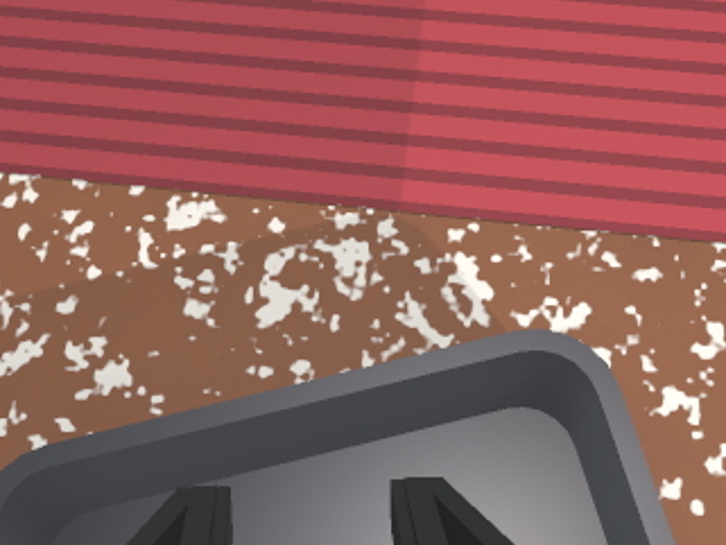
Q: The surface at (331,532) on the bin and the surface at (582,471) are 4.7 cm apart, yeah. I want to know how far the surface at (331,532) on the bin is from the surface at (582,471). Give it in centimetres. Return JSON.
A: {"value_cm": 4.7}
